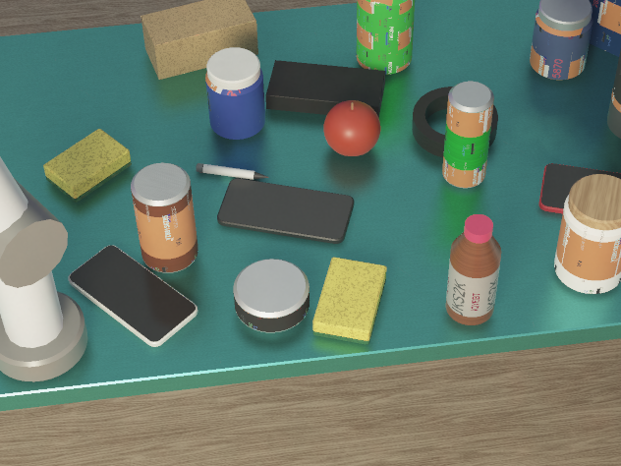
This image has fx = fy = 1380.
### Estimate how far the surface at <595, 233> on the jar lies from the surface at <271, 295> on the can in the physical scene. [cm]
36

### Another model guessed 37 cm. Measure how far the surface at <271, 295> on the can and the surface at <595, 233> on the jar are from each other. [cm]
36

